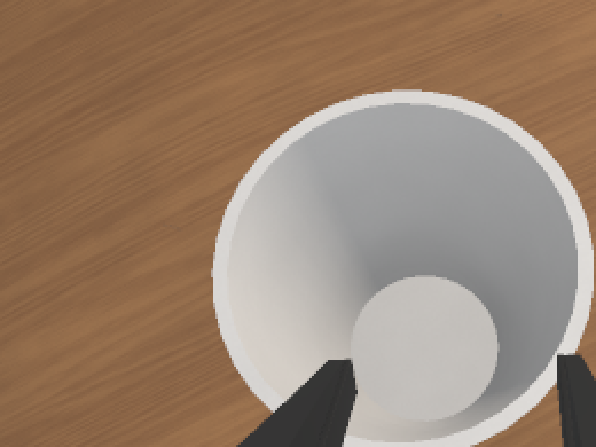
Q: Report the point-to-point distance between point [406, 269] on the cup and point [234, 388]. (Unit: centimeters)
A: 6.5 cm
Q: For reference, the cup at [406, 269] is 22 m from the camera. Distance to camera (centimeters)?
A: It looks closer to 21.6 cm, so I'd double-check that 22 m.
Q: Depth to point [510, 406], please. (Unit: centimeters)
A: 12 cm
